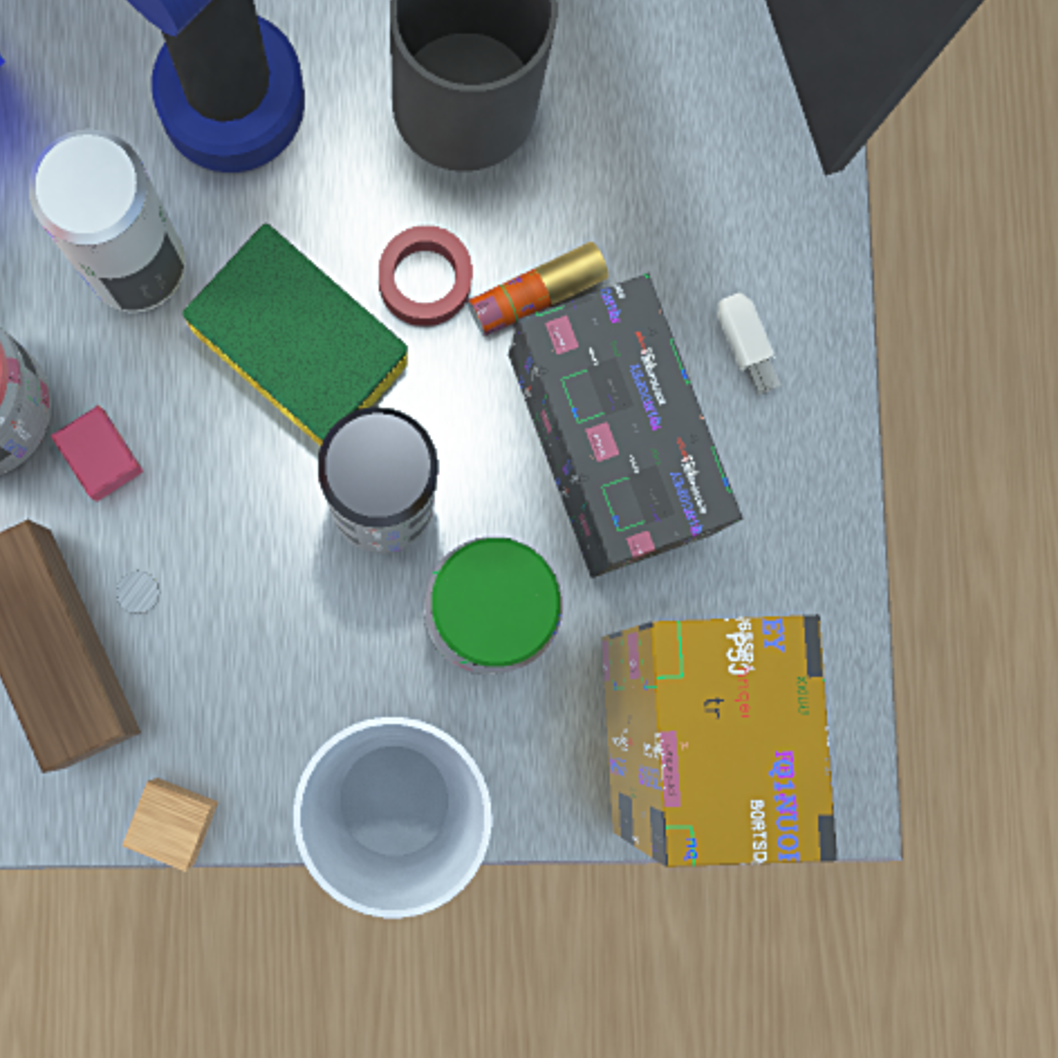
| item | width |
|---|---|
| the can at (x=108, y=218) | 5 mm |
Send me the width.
5 mm can't be right. It looks like about 5 cm.
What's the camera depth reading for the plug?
~80.8 cm
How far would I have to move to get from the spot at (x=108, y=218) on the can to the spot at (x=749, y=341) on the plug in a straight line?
~32.9 cm
